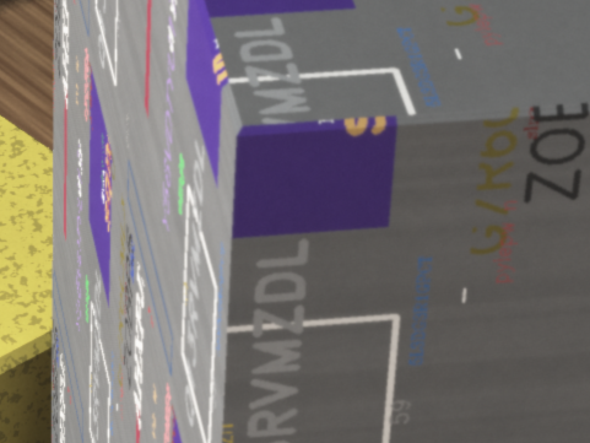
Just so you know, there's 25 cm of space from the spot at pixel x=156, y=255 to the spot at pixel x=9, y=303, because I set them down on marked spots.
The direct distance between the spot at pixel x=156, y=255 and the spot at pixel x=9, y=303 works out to 25 cm.
